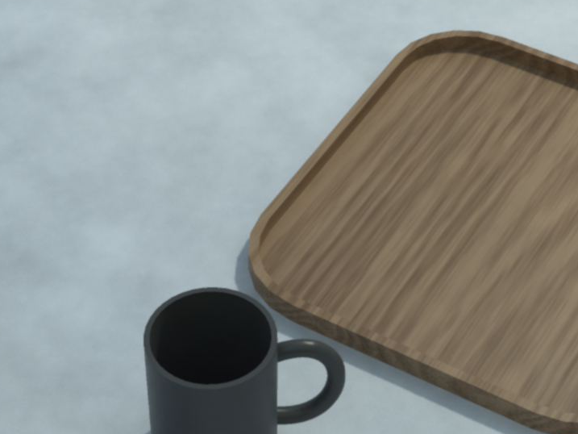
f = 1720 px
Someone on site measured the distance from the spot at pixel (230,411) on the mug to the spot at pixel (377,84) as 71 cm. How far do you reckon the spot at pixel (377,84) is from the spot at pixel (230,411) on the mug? 71 cm
